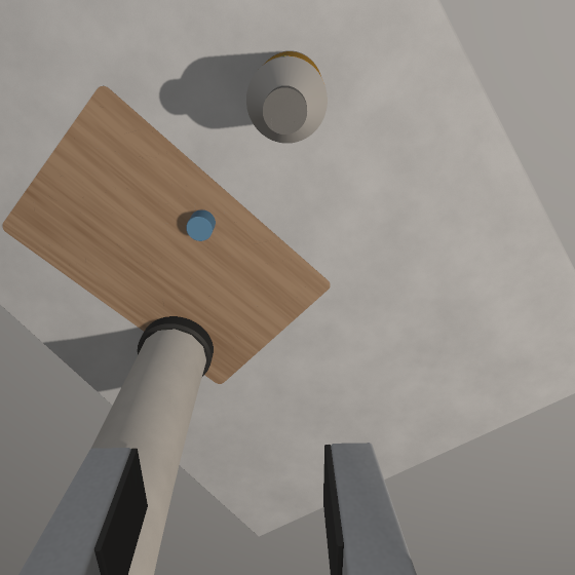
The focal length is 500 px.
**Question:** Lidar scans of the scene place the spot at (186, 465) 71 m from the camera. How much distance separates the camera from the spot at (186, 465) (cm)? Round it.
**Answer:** Roughly 71 cm. The 71 m figure must have the wrong number or unit.

